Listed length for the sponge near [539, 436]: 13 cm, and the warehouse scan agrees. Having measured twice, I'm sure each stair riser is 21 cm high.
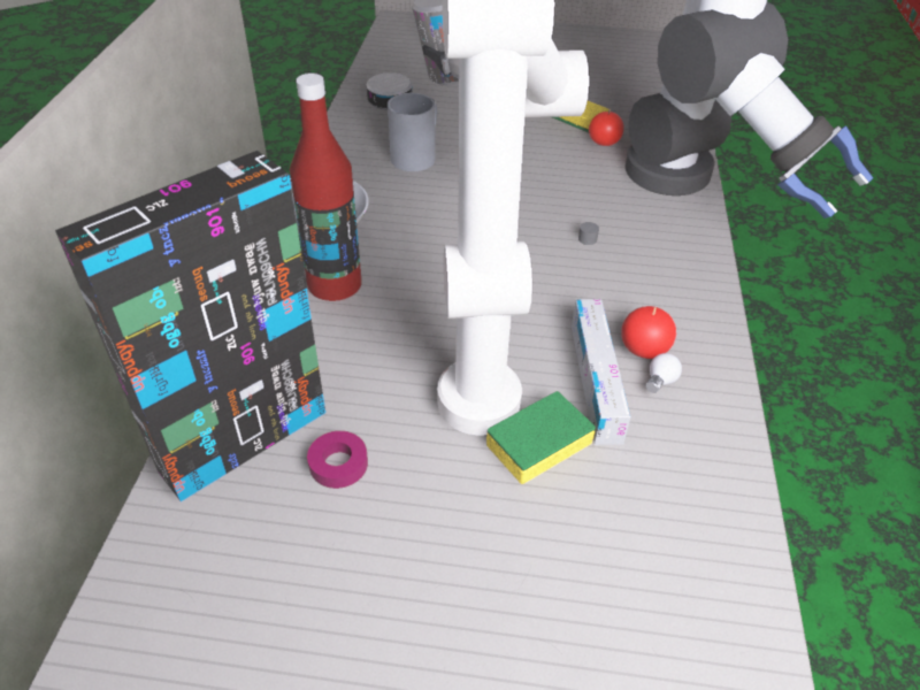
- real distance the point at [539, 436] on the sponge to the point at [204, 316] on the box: 45 cm
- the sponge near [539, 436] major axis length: 13 cm
